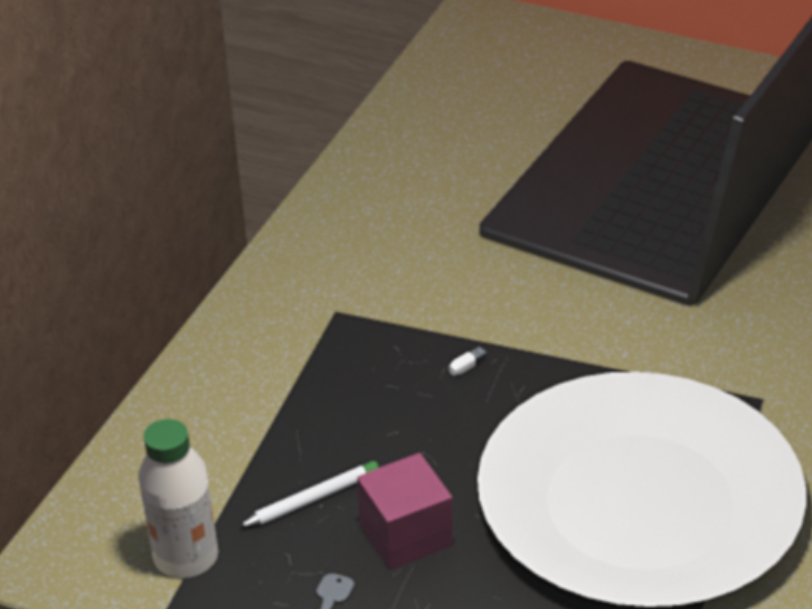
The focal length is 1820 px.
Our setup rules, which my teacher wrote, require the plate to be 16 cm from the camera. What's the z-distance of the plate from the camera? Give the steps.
Physical size ~ 23.8 cm
Endpoints: (480, 489), (805, 489)
Size in the image = 805 - 480 = 325 px
Distance = focal length * physical size / size in the image = 1820 * 23.8 / 325 = 133.3 cm
